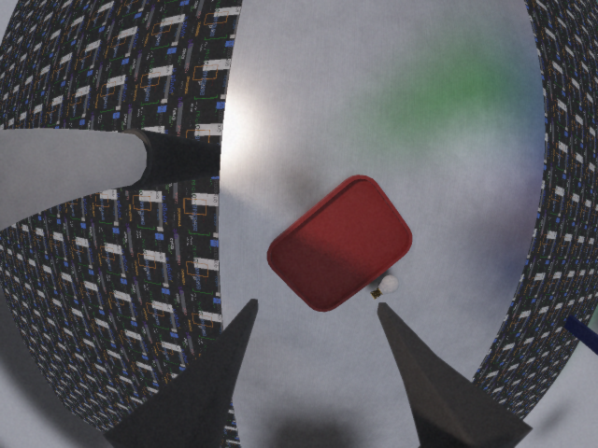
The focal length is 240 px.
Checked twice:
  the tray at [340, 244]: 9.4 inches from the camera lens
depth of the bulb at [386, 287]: 9.2 inches
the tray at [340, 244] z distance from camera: 9.4 inches
